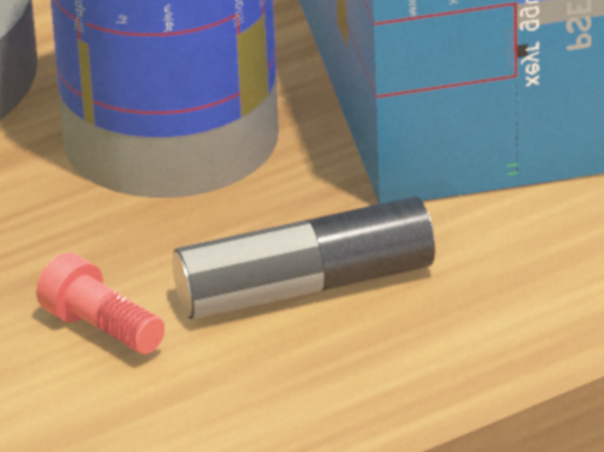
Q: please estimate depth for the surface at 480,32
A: 767 millimetres.
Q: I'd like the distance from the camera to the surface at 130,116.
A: 782 millimetres.
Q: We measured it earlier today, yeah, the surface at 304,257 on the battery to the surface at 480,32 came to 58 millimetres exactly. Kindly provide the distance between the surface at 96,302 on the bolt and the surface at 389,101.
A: 74 millimetres.
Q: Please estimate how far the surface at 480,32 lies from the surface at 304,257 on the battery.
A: 58 millimetres.
